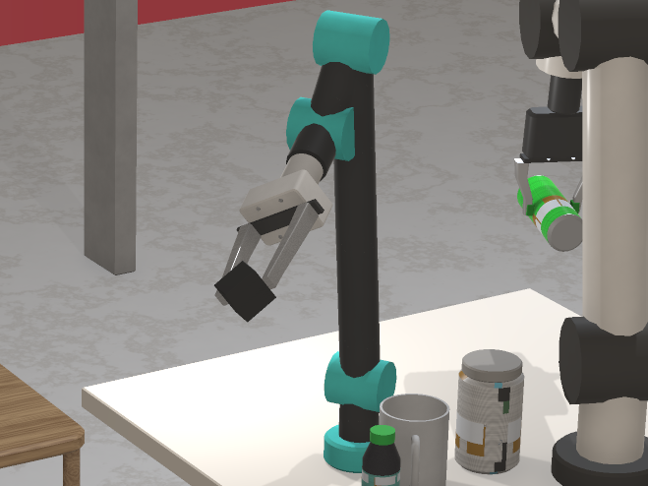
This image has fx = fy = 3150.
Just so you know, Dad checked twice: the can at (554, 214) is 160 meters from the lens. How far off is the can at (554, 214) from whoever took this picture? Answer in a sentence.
I think there's been a mix-up: it looks like 4.07 meters, not 160 meters.
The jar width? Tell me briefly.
Around 0.08 meters across.
